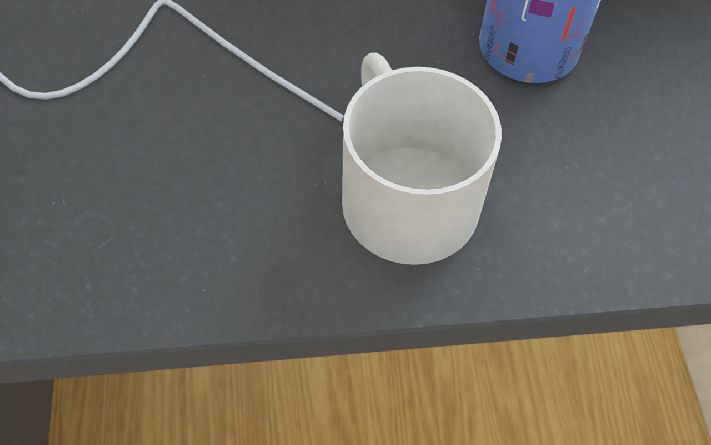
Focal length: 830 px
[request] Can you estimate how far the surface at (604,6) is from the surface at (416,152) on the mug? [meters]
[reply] 0.199 m
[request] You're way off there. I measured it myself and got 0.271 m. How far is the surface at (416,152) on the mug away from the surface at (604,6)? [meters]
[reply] 0.271 m
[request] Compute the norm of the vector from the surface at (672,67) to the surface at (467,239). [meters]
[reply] 0.287 m
